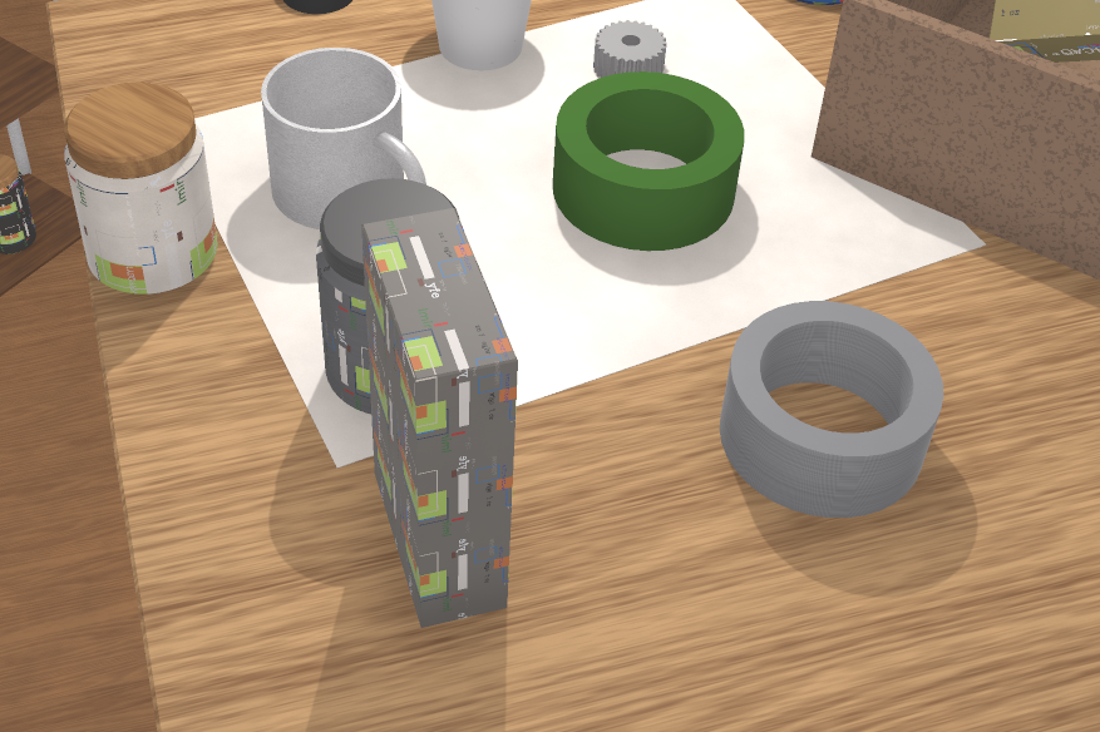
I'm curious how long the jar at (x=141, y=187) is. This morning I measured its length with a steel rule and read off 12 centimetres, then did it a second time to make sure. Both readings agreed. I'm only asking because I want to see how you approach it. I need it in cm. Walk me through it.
Physical size = 12.0 cm (given)
There's nothing to calculate: the length is 12.0 cm.
